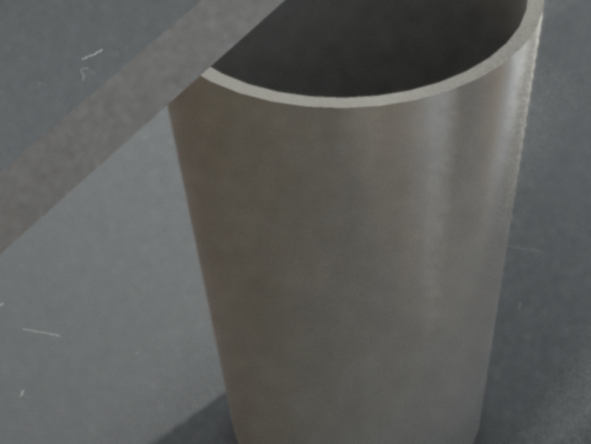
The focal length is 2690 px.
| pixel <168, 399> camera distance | 55.8cm. |
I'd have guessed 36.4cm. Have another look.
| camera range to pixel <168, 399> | 55.8cm. |
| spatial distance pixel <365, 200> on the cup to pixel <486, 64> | 3.2cm. |
